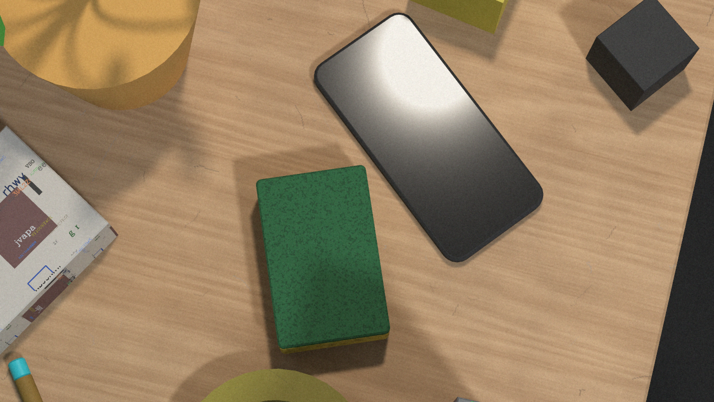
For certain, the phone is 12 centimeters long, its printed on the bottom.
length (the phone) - 12 centimeters
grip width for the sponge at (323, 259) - 5 centimeters
